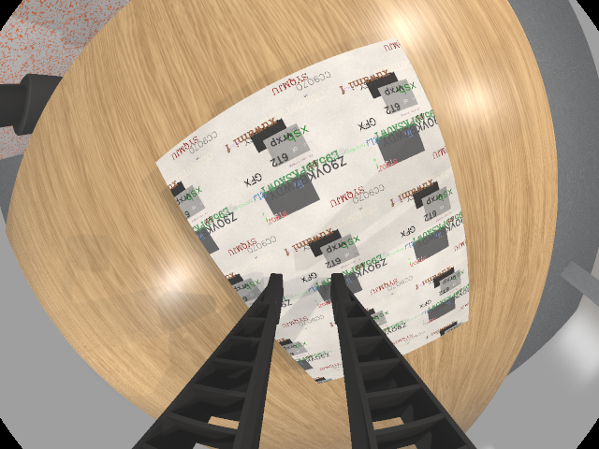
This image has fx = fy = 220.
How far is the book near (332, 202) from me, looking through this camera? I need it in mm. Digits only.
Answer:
121
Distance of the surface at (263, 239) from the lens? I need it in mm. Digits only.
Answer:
129
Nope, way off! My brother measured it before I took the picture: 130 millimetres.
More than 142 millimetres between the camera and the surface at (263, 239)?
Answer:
no
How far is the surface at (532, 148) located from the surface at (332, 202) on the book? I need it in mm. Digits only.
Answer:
232
